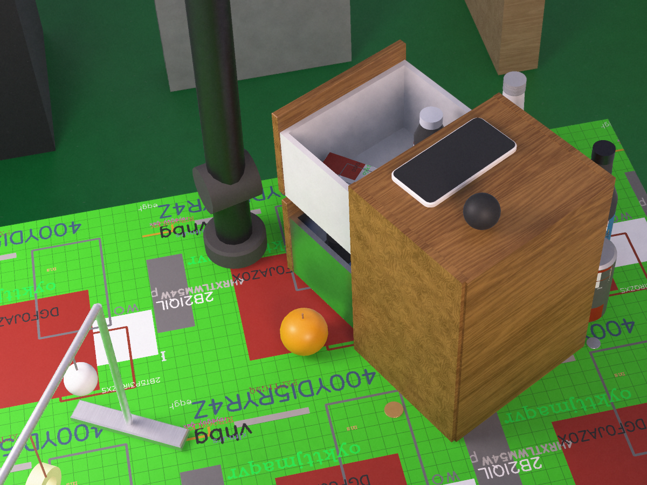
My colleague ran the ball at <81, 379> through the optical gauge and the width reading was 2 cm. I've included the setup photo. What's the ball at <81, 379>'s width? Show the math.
Actual size = 2.0 cm (your figure)
There's nothing to calculate: the width is 2.0 cm.
